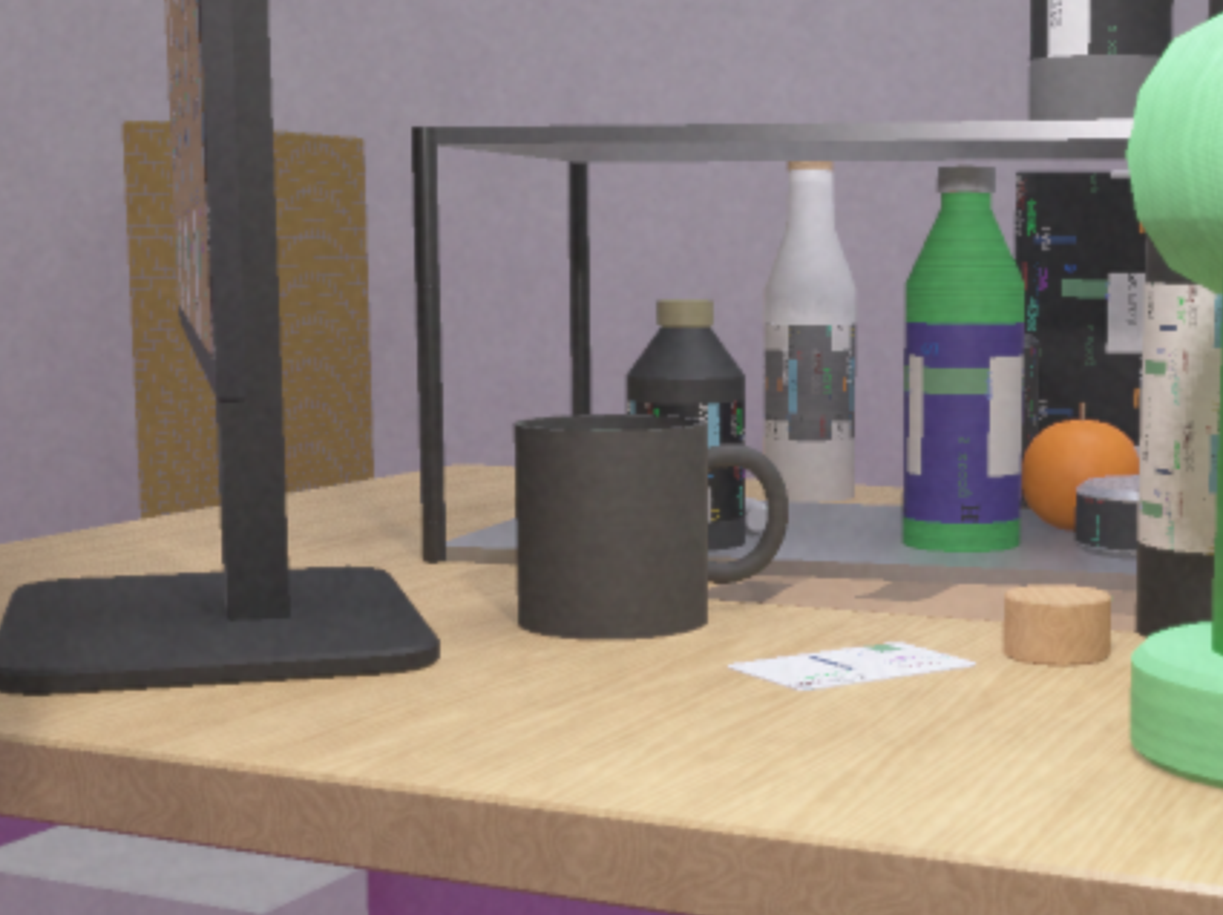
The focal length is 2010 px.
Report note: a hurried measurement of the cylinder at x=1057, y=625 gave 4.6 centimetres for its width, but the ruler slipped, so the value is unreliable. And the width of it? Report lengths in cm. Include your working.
Distance ≈ 80.7 cm
Opposite edges: (1005, 624), (1109, 624)
Apparent size = 1109 - 1005 = 104 px
Real size = distance × apparent size / focal length = 80.7 × 104 / 2010 = 4.2 cm
